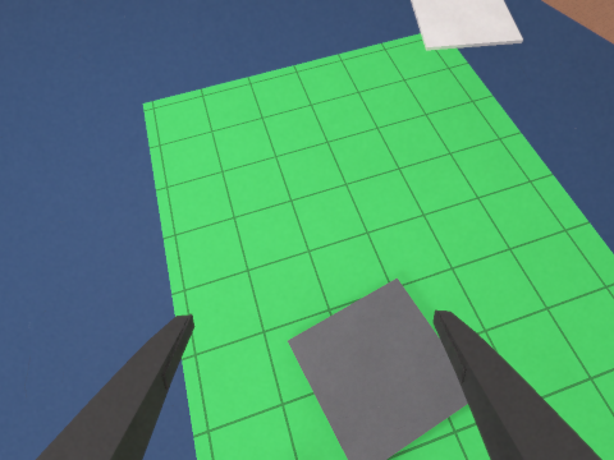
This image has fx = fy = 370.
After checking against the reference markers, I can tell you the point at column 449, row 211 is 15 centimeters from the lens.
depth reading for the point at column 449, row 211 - 15 centimeters
